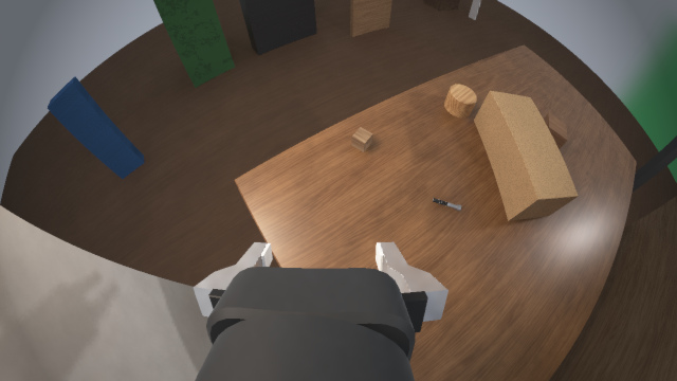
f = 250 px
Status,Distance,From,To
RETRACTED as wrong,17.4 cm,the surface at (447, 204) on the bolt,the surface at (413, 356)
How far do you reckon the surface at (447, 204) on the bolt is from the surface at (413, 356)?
The distance from the surface at (447, 204) on the bolt to the surface at (413, 356) is 20.1 cm.
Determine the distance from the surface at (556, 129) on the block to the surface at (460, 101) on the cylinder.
Measured in 3D, the distance from the surface at (556, 129) on the block to the surface at (460, 101) on the cylinder is 20.8 cm.
